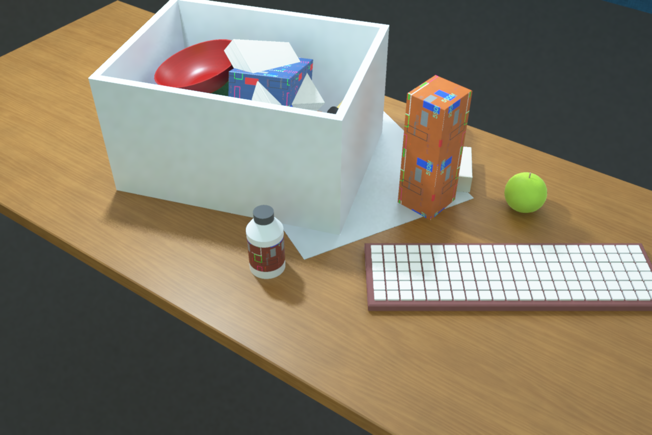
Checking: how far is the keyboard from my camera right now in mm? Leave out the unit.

1054

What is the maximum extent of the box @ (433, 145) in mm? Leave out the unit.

227

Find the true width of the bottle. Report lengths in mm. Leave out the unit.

53

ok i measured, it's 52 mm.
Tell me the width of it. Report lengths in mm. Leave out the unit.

52

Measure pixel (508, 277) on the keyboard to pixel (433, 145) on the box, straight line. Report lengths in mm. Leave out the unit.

221

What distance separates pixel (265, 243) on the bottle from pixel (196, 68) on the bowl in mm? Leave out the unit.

387

